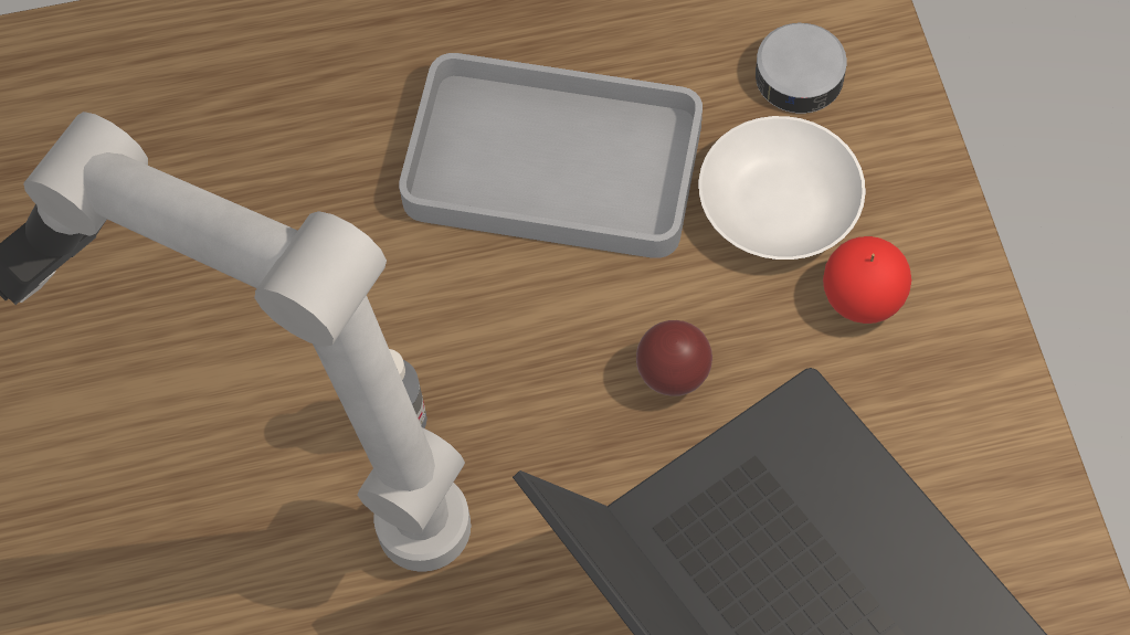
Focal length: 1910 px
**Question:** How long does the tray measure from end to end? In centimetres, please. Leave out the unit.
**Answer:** 27

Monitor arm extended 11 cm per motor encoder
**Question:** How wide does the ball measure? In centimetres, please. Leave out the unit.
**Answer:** 6

